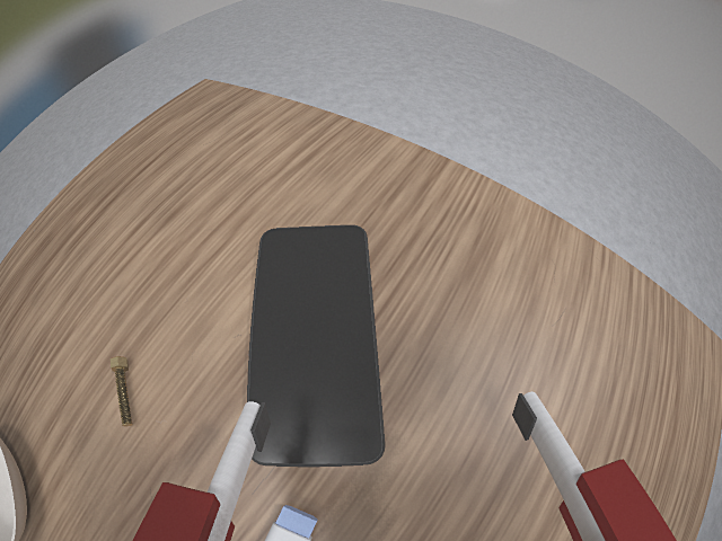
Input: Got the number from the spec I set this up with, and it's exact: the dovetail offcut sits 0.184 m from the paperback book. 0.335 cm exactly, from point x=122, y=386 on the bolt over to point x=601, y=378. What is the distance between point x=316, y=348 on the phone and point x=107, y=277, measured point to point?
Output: About 0.191 m apart.
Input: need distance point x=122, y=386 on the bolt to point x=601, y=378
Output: That 0.335 cm doesn't fit this picture. I'd estimate 0.335 m.
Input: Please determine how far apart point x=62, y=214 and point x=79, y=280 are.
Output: About 0.117 m.
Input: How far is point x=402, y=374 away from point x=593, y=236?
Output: Close to 1.607 m.
